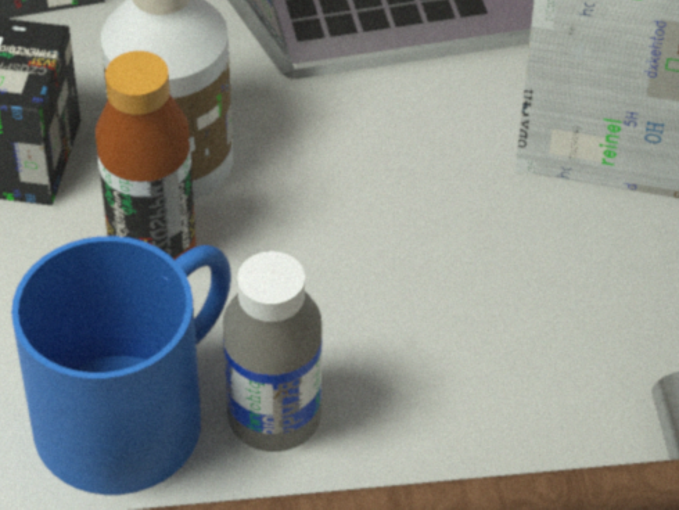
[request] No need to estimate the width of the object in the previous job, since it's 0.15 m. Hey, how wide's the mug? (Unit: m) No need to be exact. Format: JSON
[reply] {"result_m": 0.08}
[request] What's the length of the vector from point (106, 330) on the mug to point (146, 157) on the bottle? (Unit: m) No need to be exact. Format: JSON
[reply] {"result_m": 0.09}
